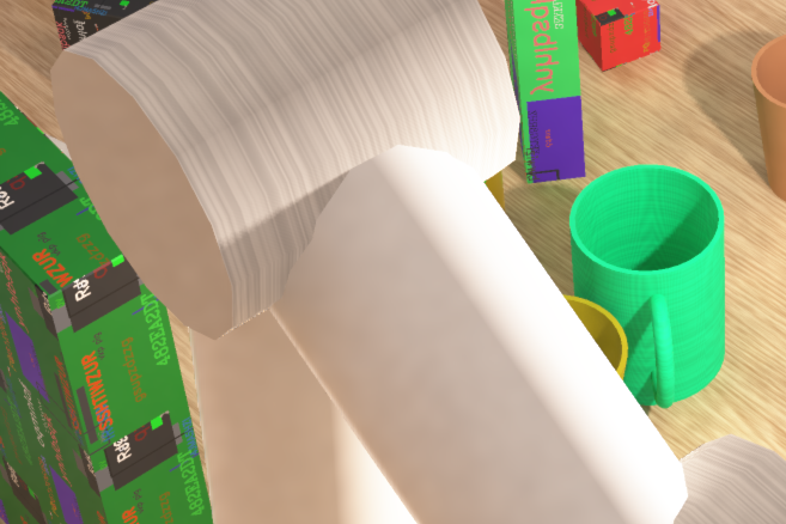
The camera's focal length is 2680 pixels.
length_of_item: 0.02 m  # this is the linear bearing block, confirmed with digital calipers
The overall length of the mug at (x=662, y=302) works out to 0.13 m.
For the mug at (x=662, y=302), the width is 0.08 m.
